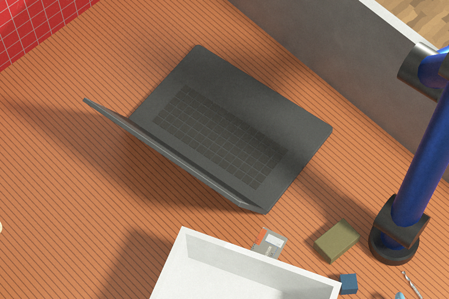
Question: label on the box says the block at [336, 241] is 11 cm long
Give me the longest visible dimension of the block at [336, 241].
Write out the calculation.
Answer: Actual size = 11.0 cm, as given
There's nothing to calculate: the length is 11.0 cm.
